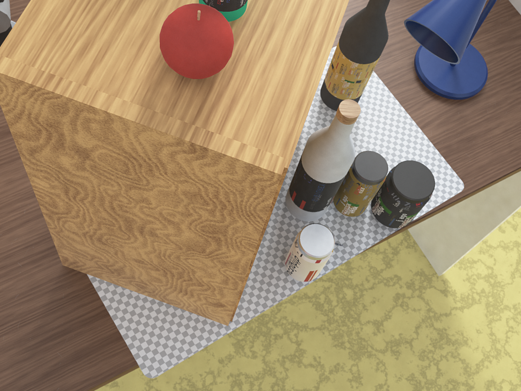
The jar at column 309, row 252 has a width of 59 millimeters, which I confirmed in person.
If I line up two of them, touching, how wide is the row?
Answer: 118 millimeters
